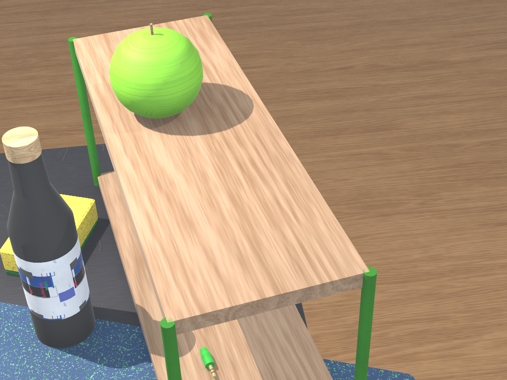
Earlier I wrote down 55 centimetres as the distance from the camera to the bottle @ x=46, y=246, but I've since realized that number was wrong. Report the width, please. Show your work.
Depth ≈ 74.6 cm
Edges: (11, 244), (76, 230)
Apparent size = sqrt((76 - 11)^2 + (244 - 230)^2) = 66 px
Focal length ≈ 840 px
Actual size = depth * apparent size / focal length = 74.6 * 66 / 840 = 5.9 cm
